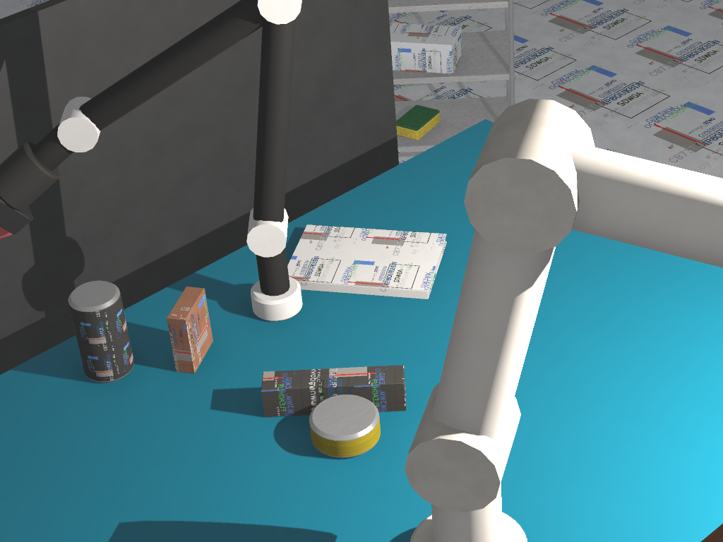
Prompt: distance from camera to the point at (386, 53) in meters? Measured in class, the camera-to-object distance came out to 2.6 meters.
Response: 2.6 meters.

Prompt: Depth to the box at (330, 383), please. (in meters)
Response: 1.85 meters.

